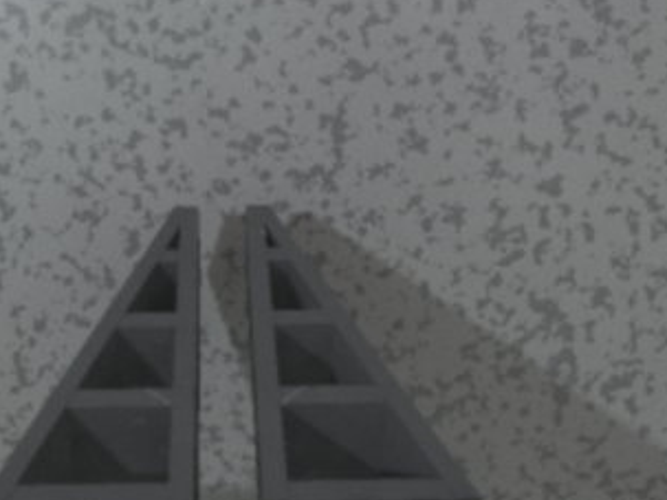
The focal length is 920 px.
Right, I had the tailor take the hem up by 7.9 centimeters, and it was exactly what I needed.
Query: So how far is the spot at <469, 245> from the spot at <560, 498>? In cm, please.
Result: The distance is about 5.3 centimeters.
